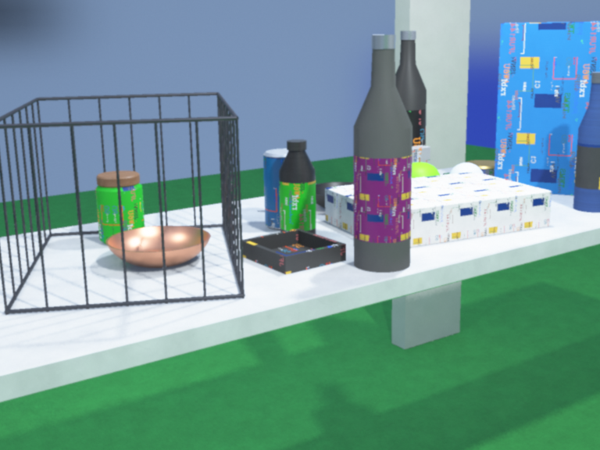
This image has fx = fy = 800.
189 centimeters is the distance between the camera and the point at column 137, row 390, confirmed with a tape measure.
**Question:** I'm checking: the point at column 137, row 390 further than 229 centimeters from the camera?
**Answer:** nope

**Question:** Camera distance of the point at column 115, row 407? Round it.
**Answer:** 181 centimeters

